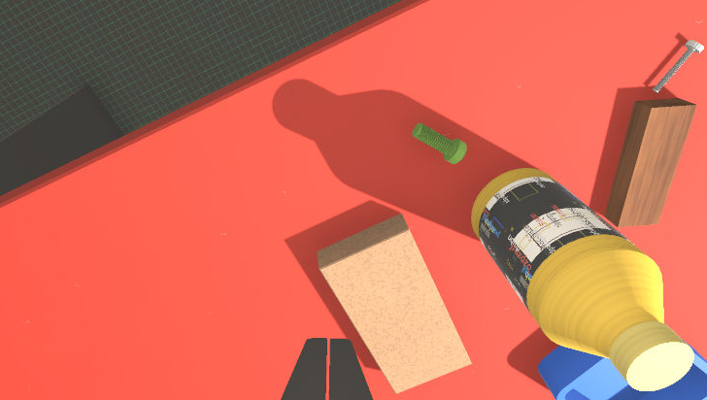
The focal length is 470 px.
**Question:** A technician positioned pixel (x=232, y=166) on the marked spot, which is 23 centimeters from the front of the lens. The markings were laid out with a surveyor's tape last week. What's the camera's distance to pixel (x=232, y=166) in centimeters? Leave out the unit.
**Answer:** 23

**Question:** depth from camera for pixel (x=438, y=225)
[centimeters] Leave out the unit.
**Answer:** 26.2

